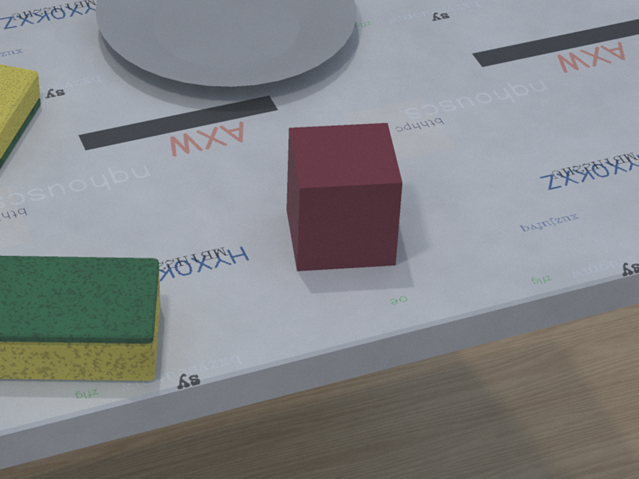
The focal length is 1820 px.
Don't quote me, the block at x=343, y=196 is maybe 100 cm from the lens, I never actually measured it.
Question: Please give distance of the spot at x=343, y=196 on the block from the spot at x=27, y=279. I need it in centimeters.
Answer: 18.5cm

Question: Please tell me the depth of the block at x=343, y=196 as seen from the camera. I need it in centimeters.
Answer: 104.9cm

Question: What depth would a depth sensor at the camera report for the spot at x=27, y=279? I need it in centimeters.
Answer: 101.7cm

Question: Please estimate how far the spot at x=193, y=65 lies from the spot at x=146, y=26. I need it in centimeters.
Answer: 5.7cm

